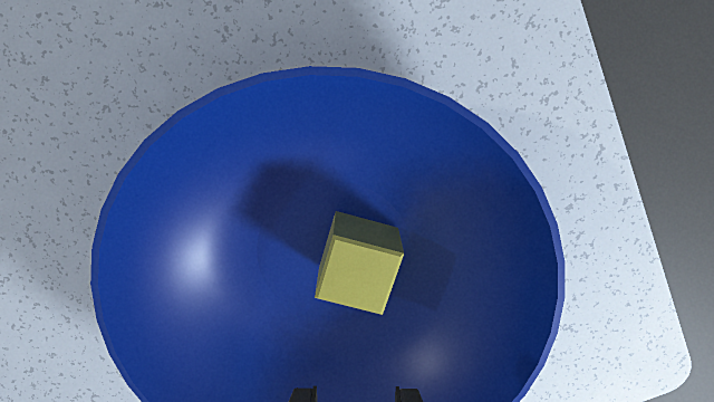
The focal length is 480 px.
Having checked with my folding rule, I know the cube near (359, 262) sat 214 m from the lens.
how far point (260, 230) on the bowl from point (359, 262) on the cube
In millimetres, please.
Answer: ~60 millimeters
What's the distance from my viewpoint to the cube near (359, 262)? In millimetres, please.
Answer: It looks closer to 214 millimeters, so I'd double-check that 214 m.
